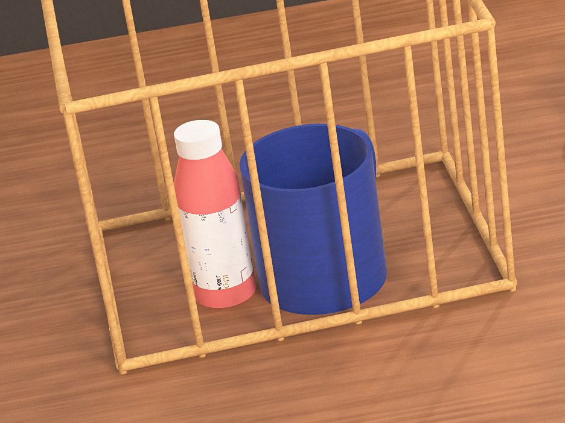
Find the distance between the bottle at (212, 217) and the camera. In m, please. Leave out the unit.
1.29

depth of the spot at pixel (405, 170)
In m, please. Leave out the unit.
1.45

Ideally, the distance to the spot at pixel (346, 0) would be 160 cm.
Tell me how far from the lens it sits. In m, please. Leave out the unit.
1.72

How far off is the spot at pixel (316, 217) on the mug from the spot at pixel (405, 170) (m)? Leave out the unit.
0.2

